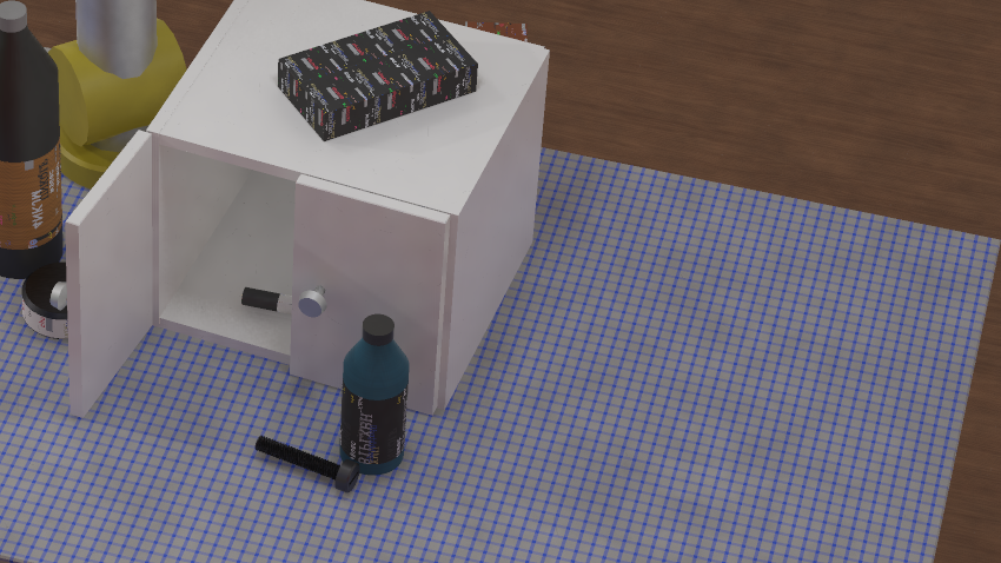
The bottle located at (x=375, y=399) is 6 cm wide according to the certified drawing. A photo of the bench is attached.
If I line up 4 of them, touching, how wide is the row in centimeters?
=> That comes to 24 cm.
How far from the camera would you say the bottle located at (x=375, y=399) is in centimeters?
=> 322 cm from the camera.
